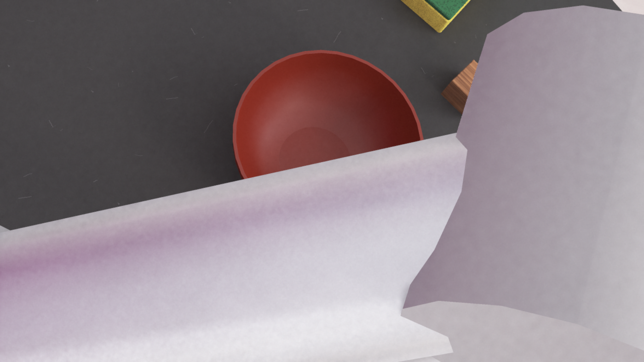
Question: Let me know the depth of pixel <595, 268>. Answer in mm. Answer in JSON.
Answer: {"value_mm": 351}

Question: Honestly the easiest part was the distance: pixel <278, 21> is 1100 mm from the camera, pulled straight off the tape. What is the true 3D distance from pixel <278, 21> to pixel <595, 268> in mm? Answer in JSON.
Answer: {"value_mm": 772}

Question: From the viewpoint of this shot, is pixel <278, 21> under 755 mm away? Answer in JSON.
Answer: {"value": false}

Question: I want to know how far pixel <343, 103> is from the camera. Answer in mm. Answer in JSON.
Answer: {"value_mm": 1068}

